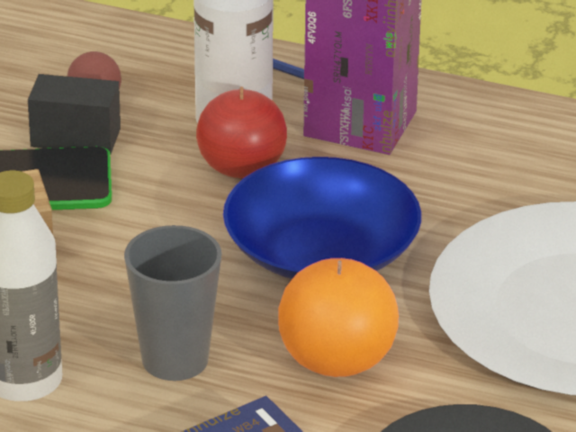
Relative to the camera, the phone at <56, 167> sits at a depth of 1.98 meters.
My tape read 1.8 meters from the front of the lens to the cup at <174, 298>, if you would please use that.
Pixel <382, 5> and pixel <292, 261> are 0.21 meters apart.
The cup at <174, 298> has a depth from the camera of 1.8 meters.
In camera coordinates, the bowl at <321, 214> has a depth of 2.01 meters.
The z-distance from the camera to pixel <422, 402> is 1.84 meters.
